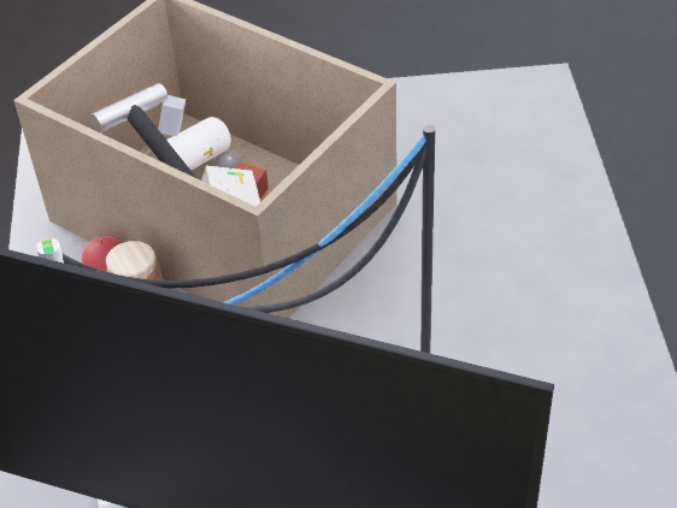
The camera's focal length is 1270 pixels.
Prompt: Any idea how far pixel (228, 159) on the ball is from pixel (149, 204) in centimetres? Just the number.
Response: 24.2

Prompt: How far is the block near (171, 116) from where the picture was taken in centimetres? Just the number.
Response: 177.3

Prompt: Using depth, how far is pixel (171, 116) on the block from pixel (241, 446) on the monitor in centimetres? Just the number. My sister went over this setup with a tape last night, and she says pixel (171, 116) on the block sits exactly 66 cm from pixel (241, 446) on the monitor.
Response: 66

